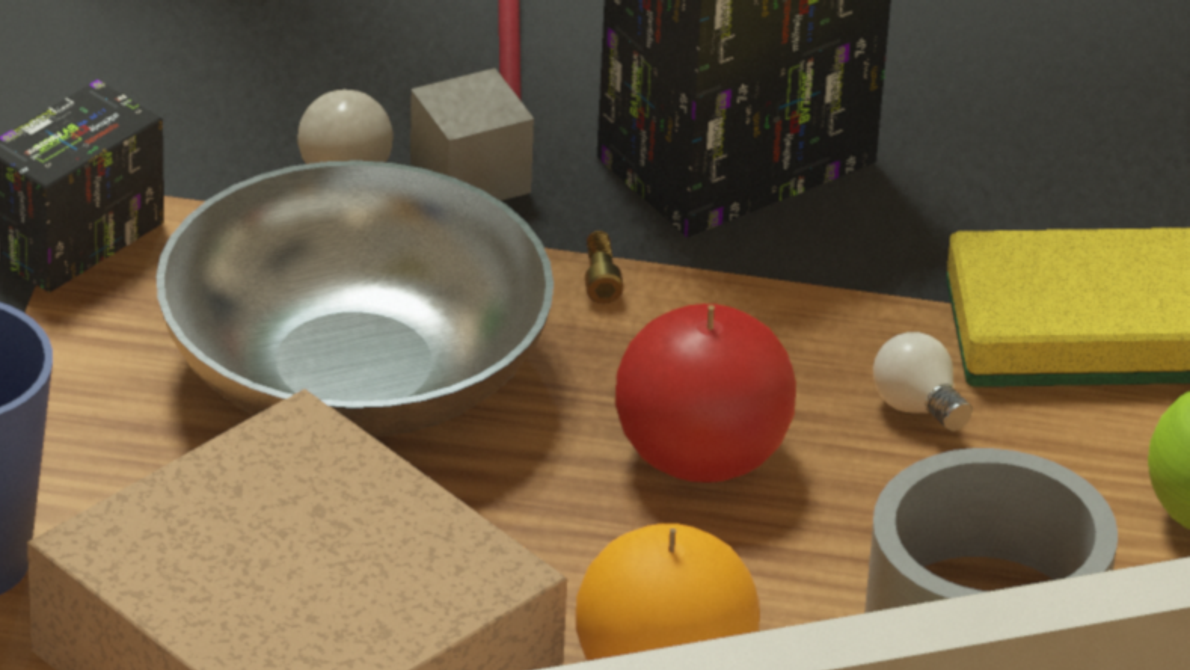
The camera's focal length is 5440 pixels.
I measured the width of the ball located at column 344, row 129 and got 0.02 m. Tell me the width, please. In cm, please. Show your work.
Real size = 2.0 cm (given)
So the width is 2.0 cm.
